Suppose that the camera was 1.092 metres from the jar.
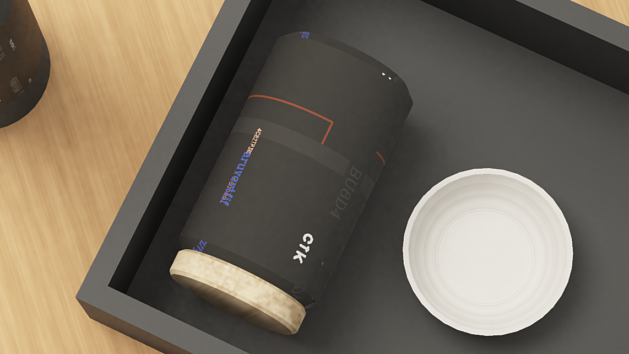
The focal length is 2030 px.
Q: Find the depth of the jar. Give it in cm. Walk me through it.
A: Depth = 109.2 cm (from the question)
No estimate is needed, so the answer is 109.2 cm.
